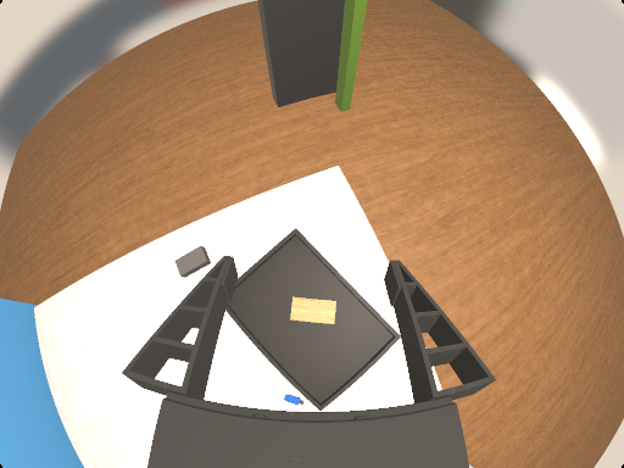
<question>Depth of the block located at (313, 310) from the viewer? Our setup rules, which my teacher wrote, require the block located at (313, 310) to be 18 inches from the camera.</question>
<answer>14.3 inches.</answer>
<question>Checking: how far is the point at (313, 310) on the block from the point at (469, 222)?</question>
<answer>58.6 inches.</answer>
